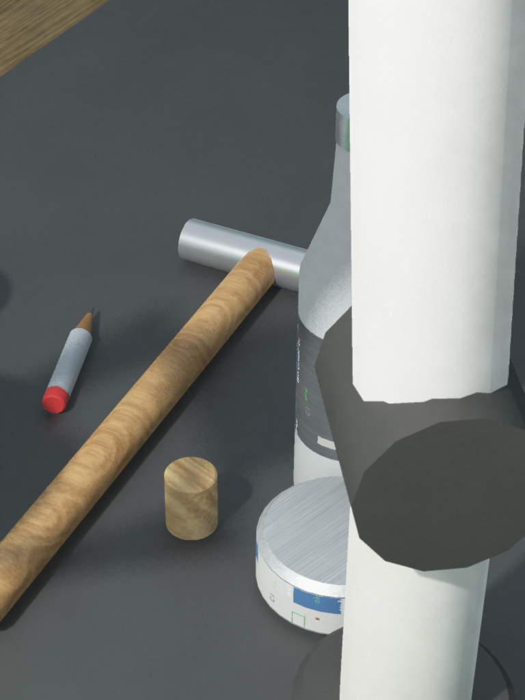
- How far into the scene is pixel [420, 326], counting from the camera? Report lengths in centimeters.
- 57.6 centimeters
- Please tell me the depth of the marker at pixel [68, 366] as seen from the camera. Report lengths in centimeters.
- 95.4 centimeters
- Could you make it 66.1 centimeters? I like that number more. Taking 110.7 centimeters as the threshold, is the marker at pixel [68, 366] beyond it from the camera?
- no
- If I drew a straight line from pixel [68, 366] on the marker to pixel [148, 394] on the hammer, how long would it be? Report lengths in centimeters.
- 6.3 centimeters
